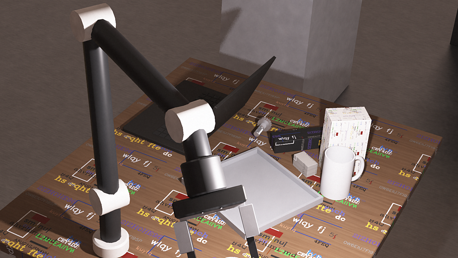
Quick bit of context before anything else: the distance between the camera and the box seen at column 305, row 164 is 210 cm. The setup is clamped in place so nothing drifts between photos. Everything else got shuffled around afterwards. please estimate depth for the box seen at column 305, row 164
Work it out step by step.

Depth: about 210.0 cm (given)
So the depth is 210.0 cm.
